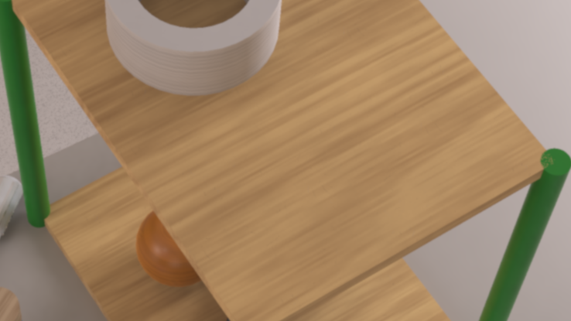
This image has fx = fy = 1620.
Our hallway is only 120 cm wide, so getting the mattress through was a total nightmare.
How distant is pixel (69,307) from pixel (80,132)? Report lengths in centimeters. around 120.2 cm
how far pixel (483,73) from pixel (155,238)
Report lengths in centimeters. around 34.8 cm
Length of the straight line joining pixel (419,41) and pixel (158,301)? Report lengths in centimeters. around 34.2 cm
